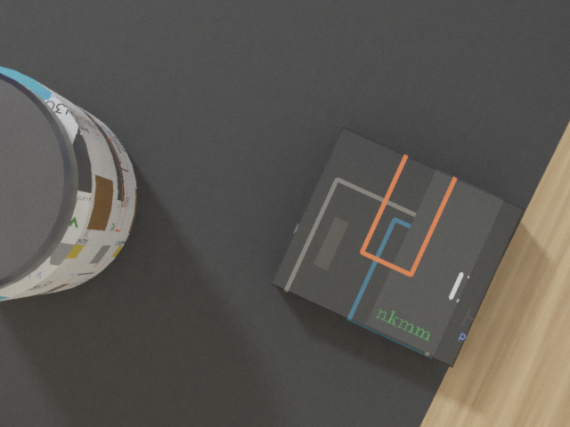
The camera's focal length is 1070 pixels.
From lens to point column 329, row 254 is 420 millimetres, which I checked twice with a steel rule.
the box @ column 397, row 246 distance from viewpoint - 419 millimetres.
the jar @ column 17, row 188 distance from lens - 337 millimetres.
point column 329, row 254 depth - 420 millimetres.
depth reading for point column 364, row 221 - 420 millimetres.
